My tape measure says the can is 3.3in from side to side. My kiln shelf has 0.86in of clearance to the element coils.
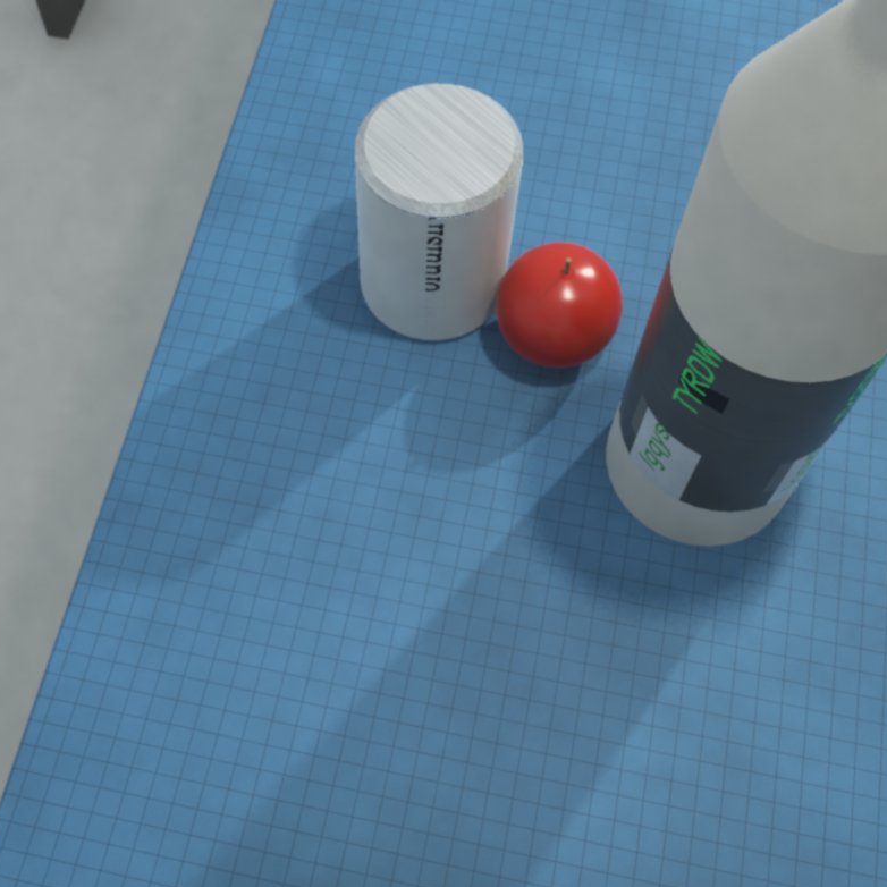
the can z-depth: 25.1in
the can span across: 3.3in
